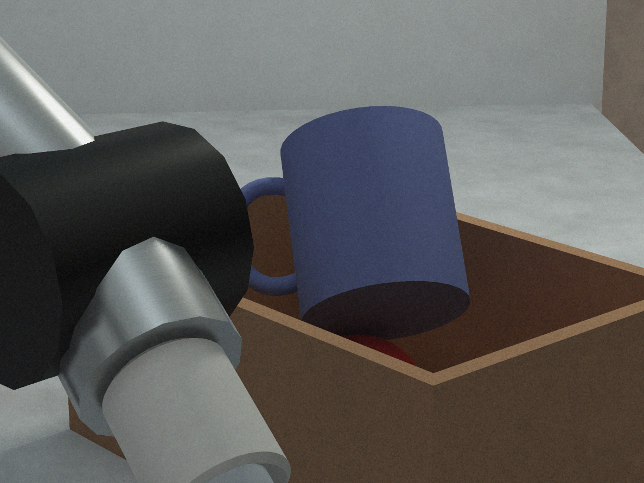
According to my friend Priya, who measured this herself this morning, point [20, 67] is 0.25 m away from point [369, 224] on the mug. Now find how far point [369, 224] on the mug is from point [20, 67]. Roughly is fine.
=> 0.25 m
